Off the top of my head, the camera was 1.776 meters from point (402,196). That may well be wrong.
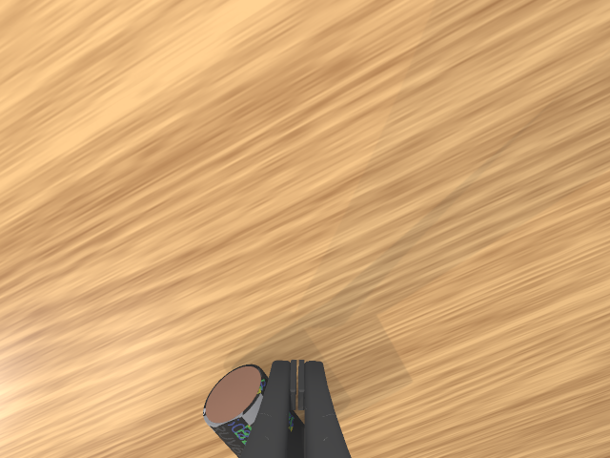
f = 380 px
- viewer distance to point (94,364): 0.149 meters
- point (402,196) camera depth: 0.123 meters
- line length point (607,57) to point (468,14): 0.043 meters
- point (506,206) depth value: 0.126 meters
